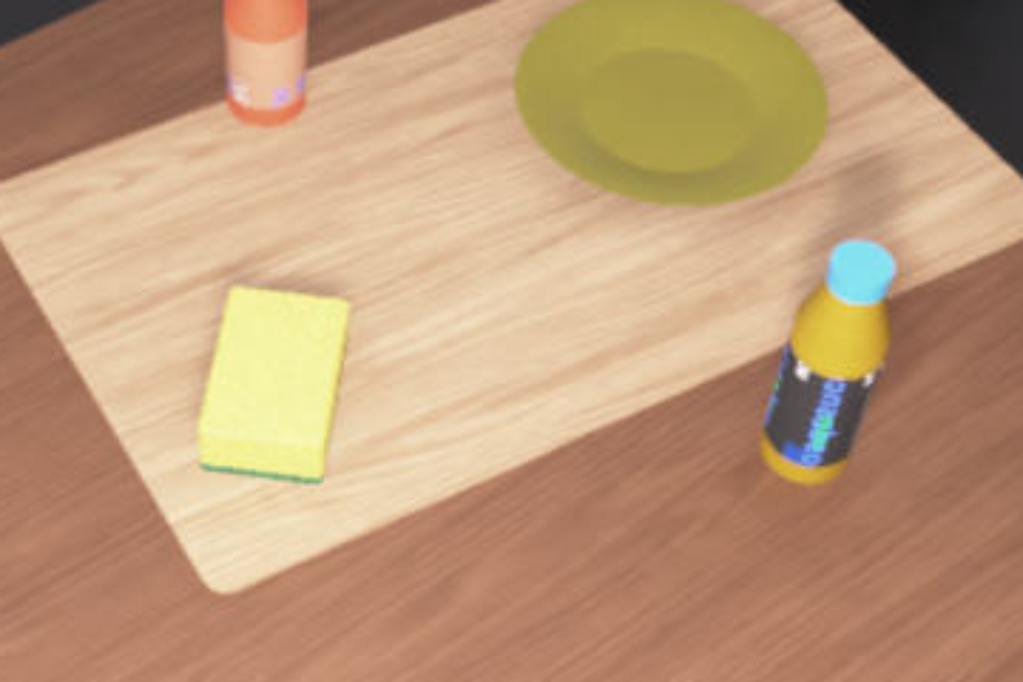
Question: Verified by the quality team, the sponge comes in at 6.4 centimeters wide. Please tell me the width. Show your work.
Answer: True size = 6.4 cm (as stated)
No estimate is needed, so the answer is 6.4 cm.
